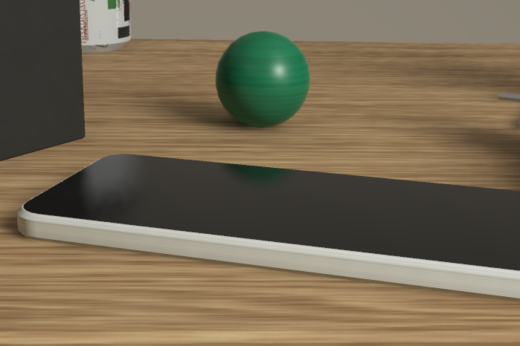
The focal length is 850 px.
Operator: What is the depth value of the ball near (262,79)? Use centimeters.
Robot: 36.3
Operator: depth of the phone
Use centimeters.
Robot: 23.9
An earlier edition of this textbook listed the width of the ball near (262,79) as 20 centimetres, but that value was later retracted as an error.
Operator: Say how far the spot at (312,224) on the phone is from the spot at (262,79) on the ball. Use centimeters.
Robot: 14
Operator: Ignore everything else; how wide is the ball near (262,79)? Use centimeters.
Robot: 4.1
